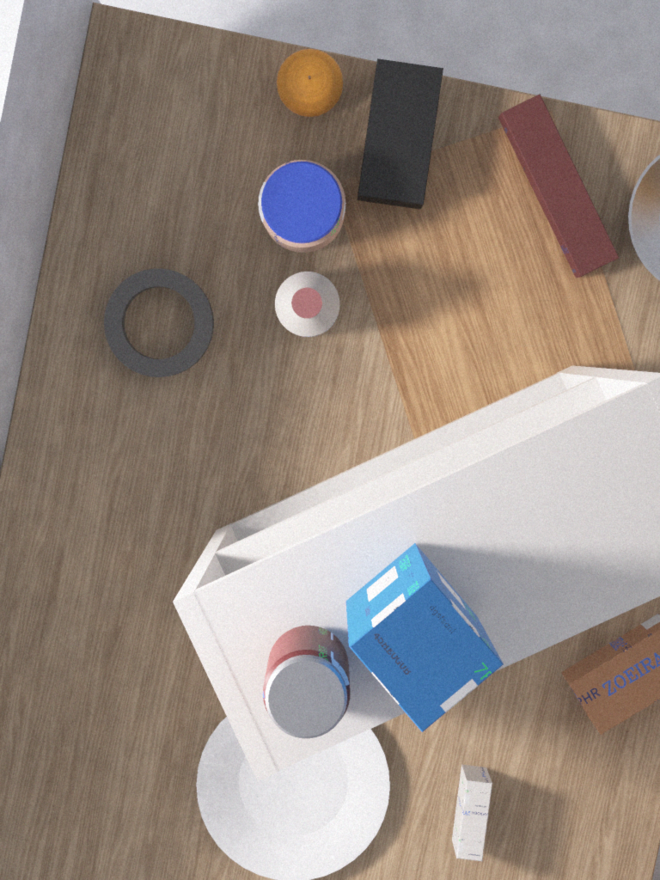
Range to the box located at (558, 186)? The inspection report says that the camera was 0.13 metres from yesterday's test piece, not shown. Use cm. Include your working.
True size ≈ 4.8 cm
Edge pixels: (536, 196), (578, 176)
Apparent size = √((578 - 536)² + (196 - 176)²) = 47 px
Focal length ≈ 1750 px
Distance from the camera = focal length × true size / apparent size = 1750 × 4.8 / 47 = 178.7 cm
